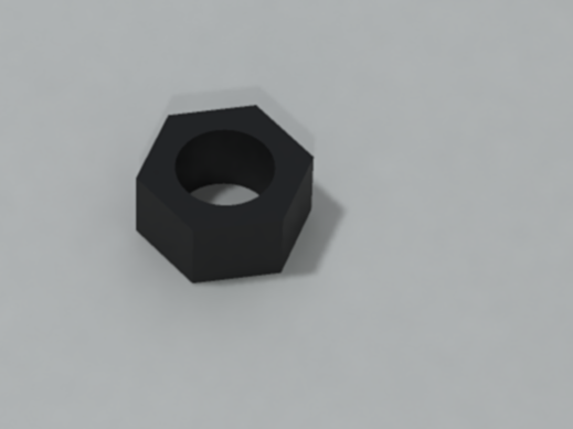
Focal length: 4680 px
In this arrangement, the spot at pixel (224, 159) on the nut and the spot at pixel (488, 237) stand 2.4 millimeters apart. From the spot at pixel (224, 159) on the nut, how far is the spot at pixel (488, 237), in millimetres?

That 2.4 millimeters doesn't fit this picture. I'd estimate 46 millimeters.

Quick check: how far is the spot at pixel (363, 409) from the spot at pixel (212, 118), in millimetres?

Looks like 58 millimeters.

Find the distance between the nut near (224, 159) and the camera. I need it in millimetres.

779 millimeters from the camera.

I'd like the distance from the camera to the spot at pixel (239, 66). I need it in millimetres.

801 millimeters.

